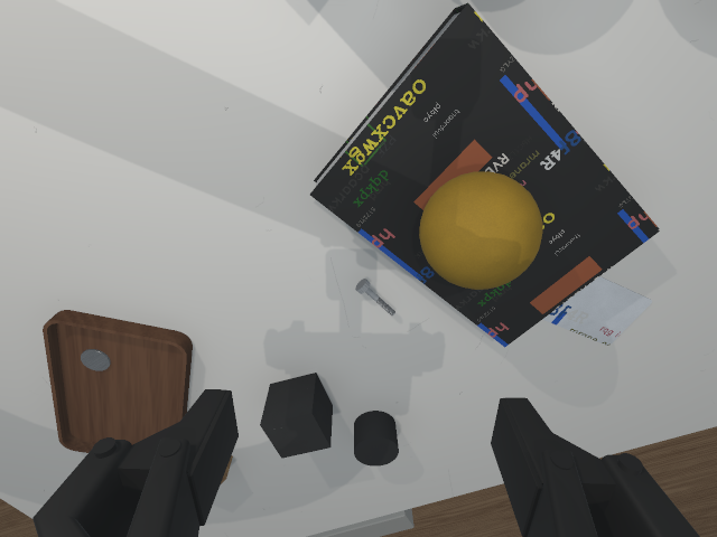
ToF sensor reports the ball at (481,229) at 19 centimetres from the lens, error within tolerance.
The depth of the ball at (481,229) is 19 centimetres.
